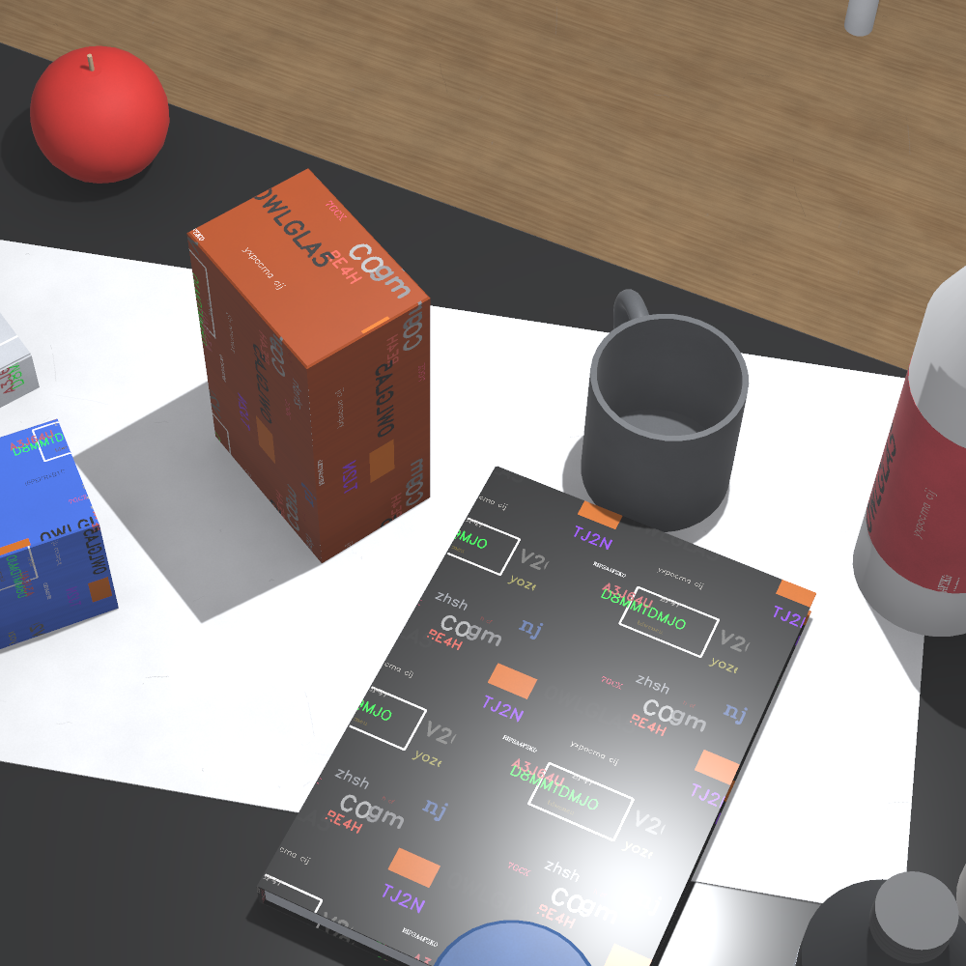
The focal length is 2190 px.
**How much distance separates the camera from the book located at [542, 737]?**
Roughly 98.7 centimetres

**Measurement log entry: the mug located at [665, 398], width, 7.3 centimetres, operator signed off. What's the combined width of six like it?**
43.8 centimetres

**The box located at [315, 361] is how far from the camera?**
Roughly 93.2 centimetres

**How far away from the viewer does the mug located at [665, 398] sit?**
Roughly 110.4 centimetres

